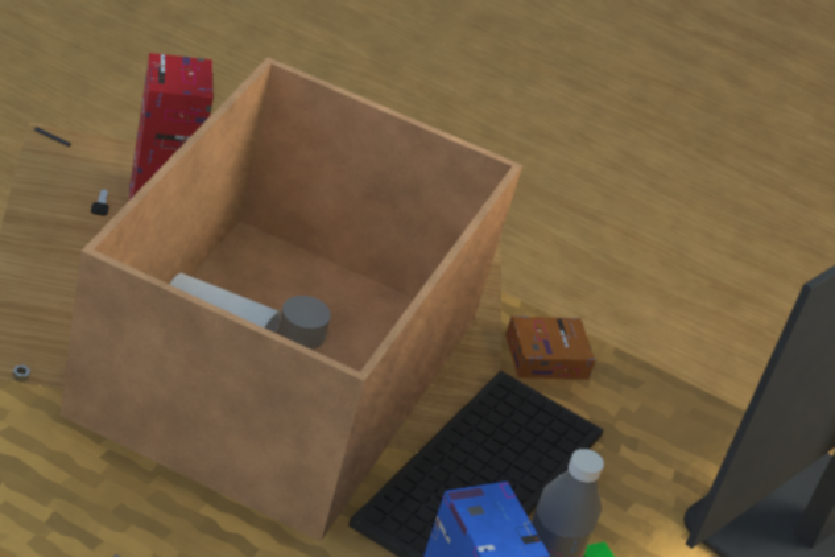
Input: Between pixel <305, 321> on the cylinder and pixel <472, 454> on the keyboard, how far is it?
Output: 0.23 metres
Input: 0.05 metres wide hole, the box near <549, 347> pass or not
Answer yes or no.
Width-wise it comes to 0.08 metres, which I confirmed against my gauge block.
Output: no
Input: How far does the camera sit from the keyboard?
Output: 1.99 metres
